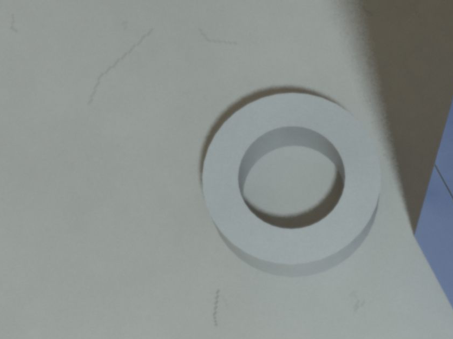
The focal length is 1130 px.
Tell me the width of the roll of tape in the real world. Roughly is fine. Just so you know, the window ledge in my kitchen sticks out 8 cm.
5 cm
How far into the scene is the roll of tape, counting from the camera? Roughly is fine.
35 cm, roughly.
